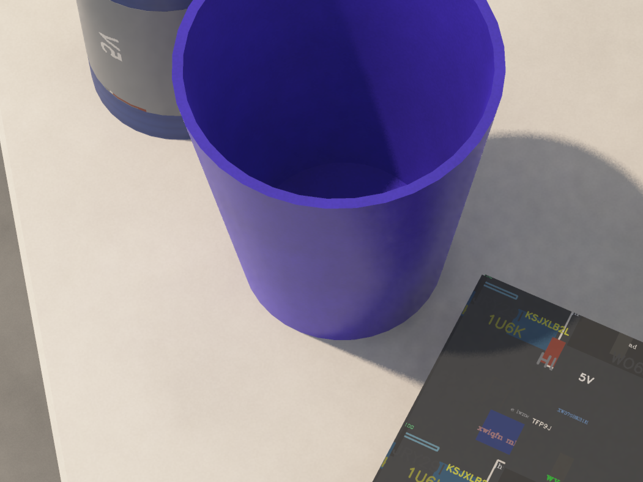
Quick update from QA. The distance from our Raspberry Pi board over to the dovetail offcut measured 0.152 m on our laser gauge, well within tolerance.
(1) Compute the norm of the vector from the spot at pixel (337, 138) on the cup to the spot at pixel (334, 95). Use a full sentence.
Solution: The Euclidean distance from the spot at pixel (337, 138) on the cup to the spot at pixel (334, 95) measures 0.022 m.
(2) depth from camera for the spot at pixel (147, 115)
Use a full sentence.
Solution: The scene depth at the spot at pixel (147, 115) is 0.741 m.
